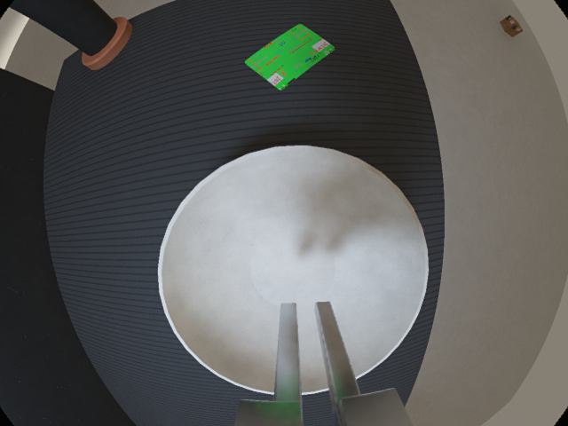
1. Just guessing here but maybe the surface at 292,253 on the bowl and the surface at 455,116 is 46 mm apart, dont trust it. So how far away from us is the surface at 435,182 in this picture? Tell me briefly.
Estimated at 194 mm.
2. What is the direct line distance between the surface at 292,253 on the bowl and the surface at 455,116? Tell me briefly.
1259 mm
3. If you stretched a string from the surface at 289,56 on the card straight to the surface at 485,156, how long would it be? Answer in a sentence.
I'd say 1374 mm.
